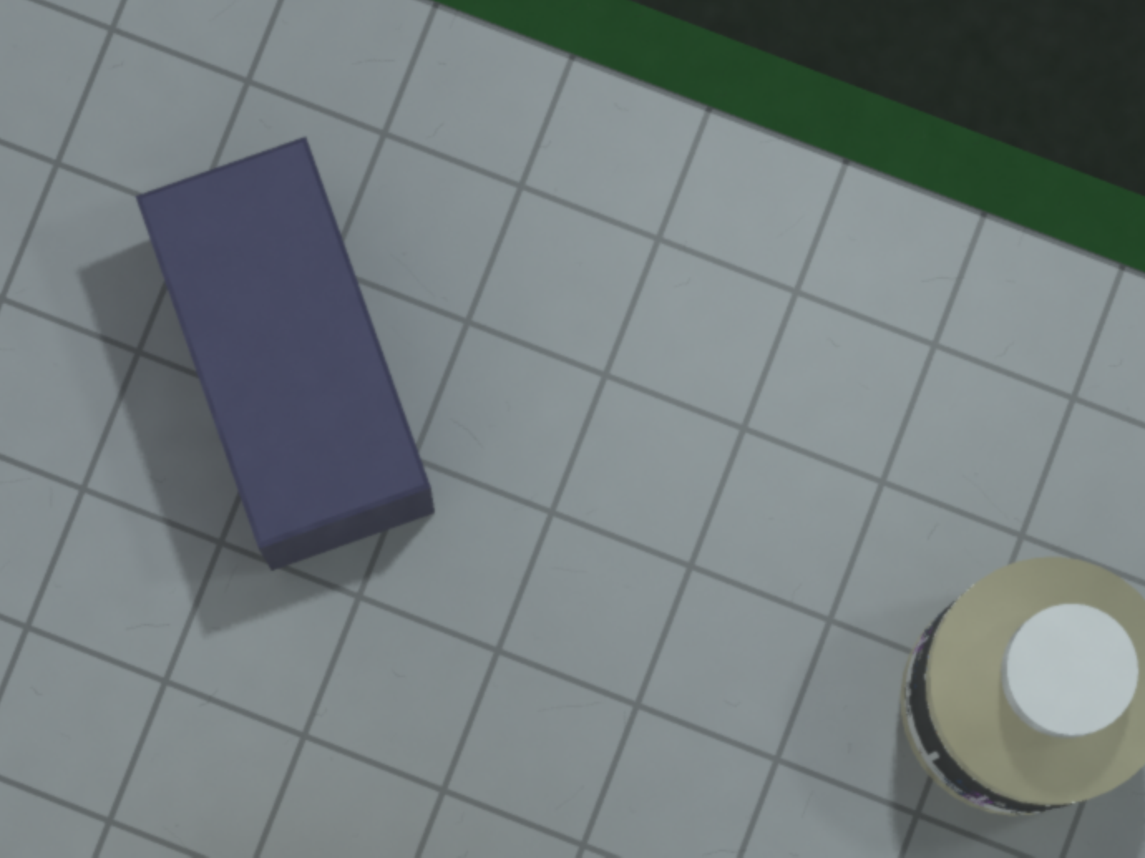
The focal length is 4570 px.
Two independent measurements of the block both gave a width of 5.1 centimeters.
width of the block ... 5.1 centimeters
